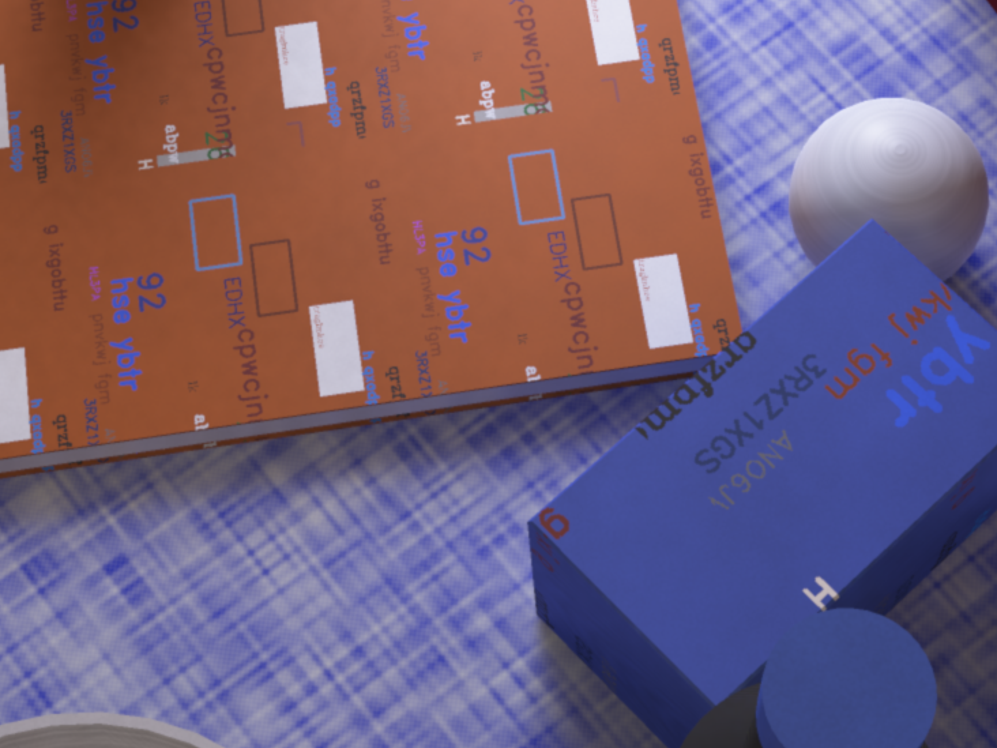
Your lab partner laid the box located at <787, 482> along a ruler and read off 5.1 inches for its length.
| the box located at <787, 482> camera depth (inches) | 21 |
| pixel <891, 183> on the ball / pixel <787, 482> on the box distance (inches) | 3.8 |
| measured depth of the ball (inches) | 23 |
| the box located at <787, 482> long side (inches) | 5.1 |
